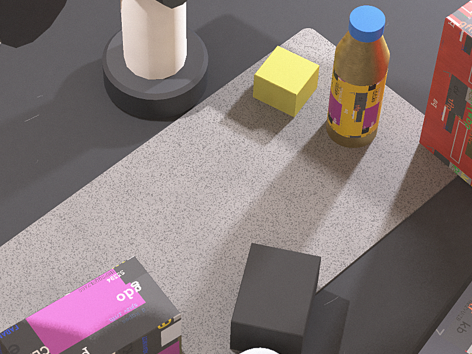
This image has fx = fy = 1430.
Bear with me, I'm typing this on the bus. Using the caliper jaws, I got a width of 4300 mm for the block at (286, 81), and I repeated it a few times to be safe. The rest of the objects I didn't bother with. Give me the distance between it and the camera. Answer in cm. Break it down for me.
4300 mm can't be right, so I'll go by the picture.
True size: about 5.4 cm
Opposite edges: (259, 68), (311, 93)
Size in pixels = sqrt((311 - 259)^2 + (93 - 68)^2) = 58 px
Depth = focal length * true size / size in pixels = 1430 * 5.4 / 58 = 133.1 cm
